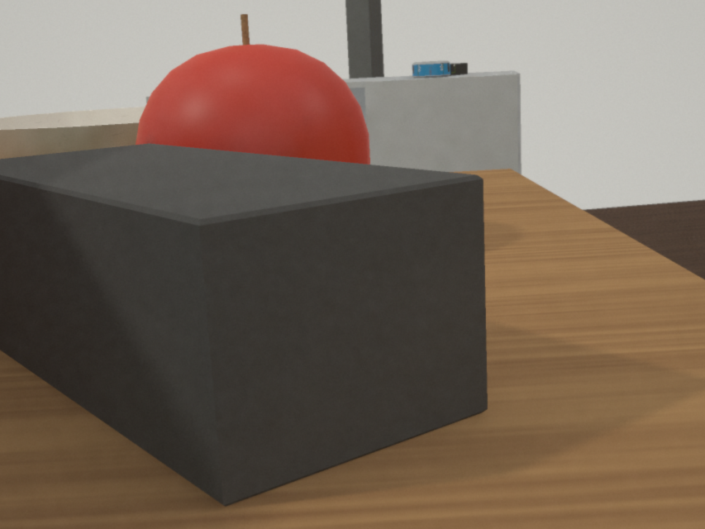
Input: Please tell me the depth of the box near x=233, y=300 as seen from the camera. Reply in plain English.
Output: 0.144 meters, roughly.
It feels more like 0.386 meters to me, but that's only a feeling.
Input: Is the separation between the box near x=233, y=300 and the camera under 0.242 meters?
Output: yes
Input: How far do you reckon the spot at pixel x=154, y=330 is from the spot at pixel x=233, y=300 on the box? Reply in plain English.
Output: The distance is about 0.022 meters.
